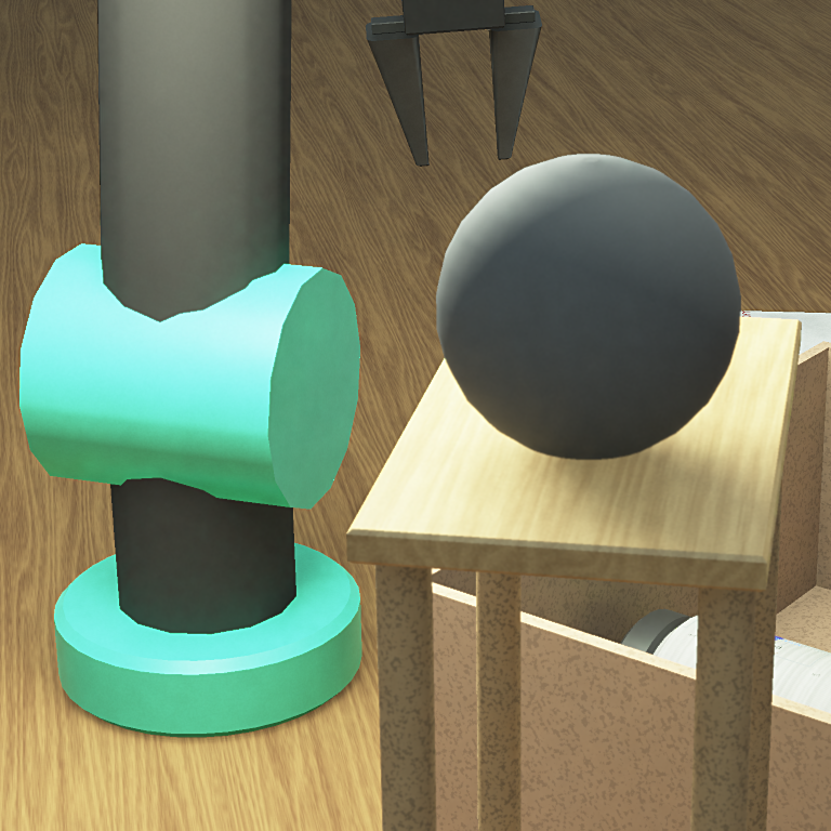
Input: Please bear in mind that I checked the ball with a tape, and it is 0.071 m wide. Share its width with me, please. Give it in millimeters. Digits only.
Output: 71
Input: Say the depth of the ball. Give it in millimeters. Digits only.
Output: 506
